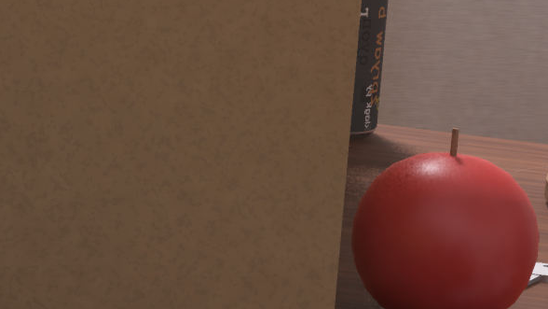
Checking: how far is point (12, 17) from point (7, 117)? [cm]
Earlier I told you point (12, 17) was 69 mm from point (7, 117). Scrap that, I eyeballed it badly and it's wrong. 3.6
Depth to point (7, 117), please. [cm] 112.2
